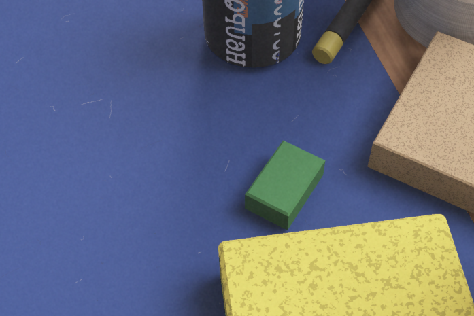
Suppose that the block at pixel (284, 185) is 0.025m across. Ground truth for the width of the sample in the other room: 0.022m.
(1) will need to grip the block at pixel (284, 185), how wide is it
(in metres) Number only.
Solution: 0.025
